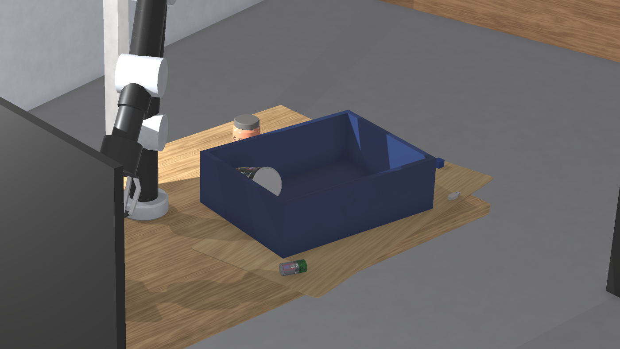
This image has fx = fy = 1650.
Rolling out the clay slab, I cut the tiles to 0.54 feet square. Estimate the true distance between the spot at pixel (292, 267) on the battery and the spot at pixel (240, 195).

about 0.8 feet

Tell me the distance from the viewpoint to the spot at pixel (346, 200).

about 11.1 feet

